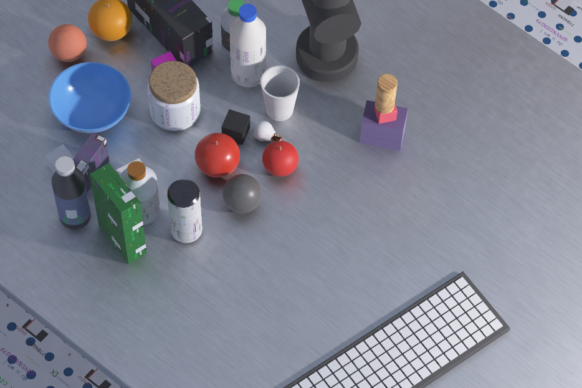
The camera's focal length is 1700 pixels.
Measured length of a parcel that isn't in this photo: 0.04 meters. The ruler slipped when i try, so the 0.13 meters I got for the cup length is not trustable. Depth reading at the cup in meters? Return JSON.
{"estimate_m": 3.02}
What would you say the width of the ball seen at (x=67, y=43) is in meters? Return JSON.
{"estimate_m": 0.07}
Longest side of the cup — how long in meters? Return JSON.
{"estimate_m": 0.1}
